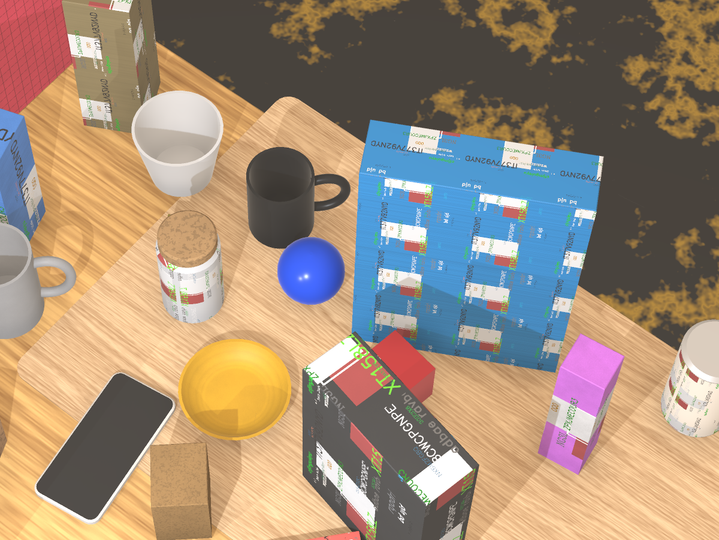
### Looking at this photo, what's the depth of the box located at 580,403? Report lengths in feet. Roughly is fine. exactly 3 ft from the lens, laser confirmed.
3 ft.

